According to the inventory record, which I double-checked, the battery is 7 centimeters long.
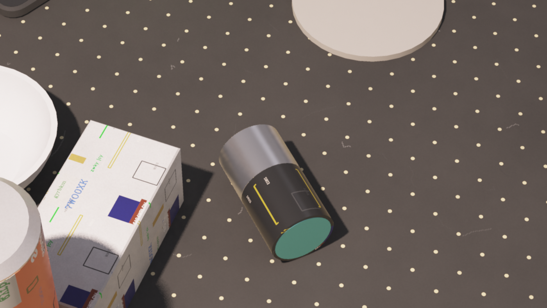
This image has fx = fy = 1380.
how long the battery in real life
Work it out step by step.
True span ≈ 7.0 cm (as stated)
So the length is 7.0 cm.
